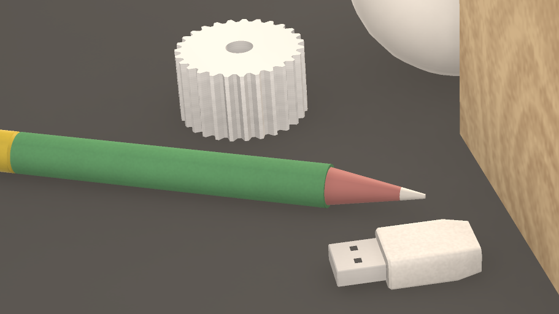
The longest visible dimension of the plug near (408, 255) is 3.6 centimeters.
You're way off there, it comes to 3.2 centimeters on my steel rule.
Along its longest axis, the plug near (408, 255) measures 3.2 centimeters.
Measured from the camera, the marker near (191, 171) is 36 centimeters away.
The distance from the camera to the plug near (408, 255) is 32.6 centimeters.
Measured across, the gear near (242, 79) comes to 3.2 centimeters.
